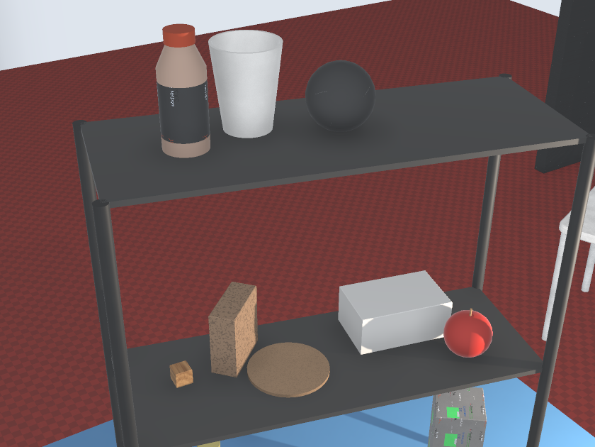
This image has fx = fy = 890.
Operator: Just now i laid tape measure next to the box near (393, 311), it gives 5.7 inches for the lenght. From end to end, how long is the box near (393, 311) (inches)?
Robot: 5.7 inches
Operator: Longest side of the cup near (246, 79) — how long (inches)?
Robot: 4.5 inches
